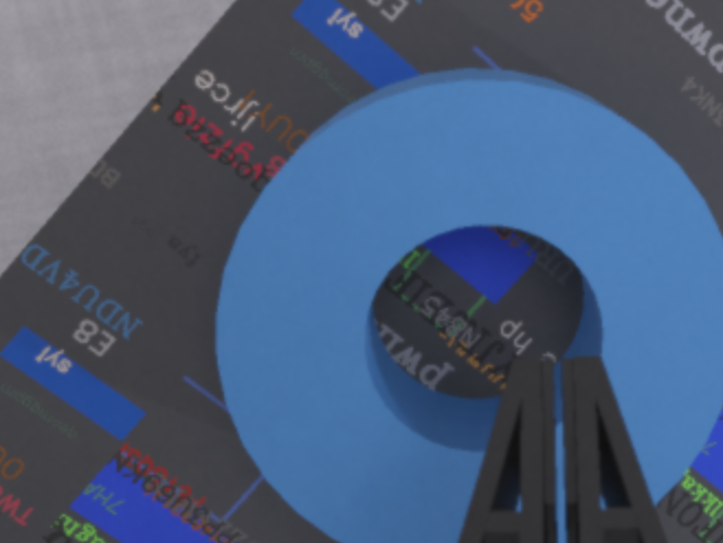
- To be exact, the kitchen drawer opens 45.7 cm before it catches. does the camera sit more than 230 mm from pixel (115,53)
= no
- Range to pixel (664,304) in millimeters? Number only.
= 137
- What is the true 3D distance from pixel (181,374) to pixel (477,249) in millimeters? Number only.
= 48
